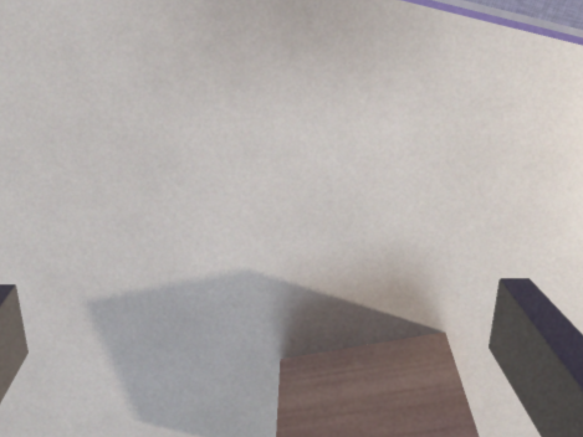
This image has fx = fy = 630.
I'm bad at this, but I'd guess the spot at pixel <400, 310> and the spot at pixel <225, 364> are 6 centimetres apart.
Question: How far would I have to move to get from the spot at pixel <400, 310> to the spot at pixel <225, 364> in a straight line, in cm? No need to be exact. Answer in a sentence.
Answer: As the crow flies, the spot at pixel <400, 310> to the spot at pixel <225, 364> is 7 centimetres.

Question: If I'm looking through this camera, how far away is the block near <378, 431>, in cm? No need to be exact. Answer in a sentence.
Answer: The block near <378, 431> has a depth from the camera of 21 centimetres.

